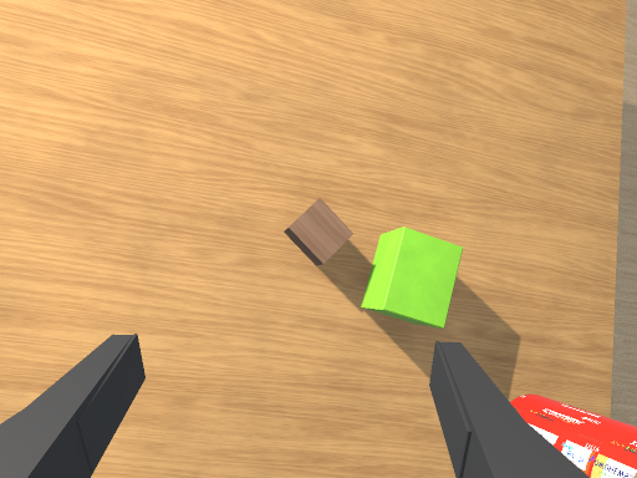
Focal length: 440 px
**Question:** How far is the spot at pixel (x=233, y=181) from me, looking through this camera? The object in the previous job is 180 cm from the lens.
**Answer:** about 31.5 cm

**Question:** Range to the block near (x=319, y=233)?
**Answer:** about 30 cm

